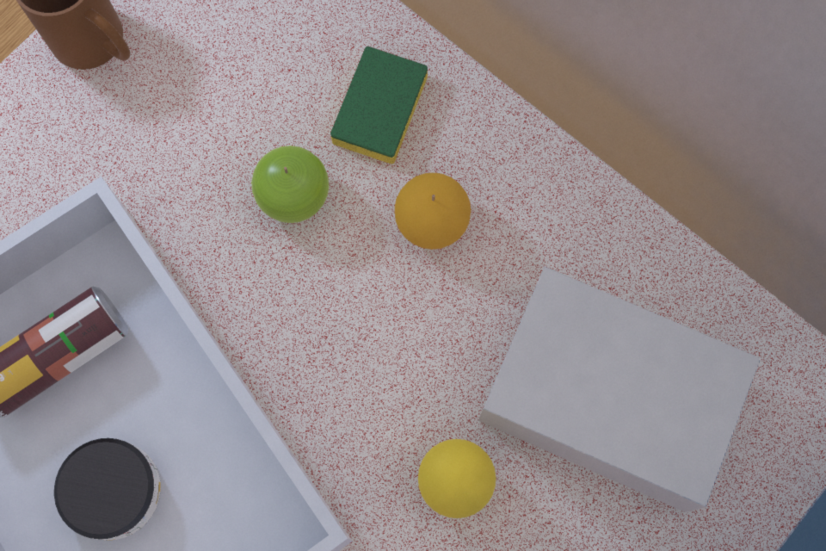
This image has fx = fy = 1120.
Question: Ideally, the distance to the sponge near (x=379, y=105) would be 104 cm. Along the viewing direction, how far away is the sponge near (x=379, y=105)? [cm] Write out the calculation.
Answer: Actual size ≈ 6.6 cm
Opposite edges: (347, 92), (411, 117)
Size in pixels = √((411 - 347)² + (117 - 92)²) = 69 px
Distance = focal length × actual size / size in pixels = 1120 × 6.6 / 69 = 107.1 cm
